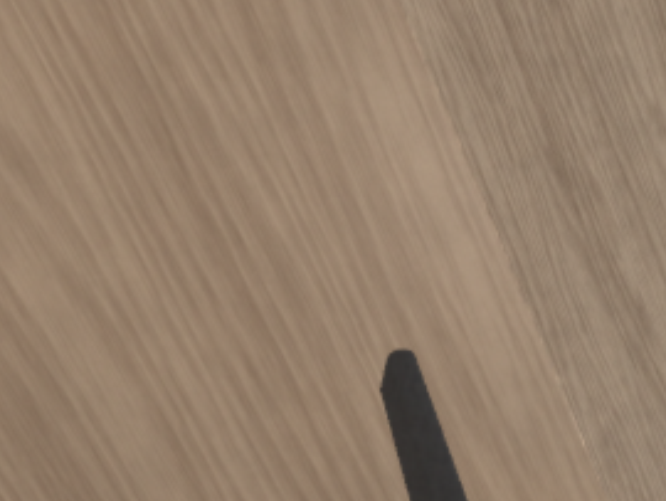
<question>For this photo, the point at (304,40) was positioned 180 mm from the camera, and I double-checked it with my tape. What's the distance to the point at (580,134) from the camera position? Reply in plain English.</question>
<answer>1146 mm.</answer>
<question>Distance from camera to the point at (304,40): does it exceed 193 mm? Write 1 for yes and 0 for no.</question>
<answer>0</answer>
